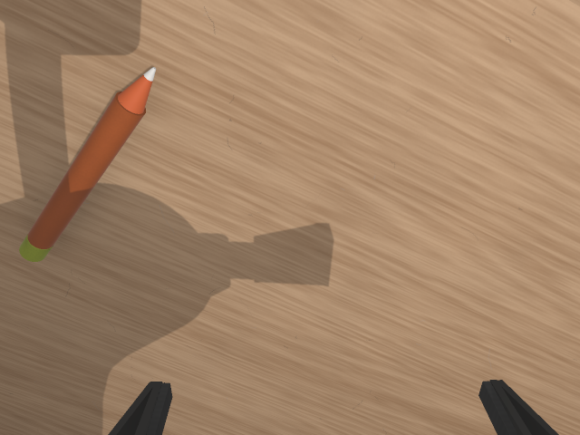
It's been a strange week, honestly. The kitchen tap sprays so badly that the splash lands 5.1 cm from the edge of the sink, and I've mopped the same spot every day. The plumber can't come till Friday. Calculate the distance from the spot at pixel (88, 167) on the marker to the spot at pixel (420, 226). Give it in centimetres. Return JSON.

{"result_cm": 16.3}

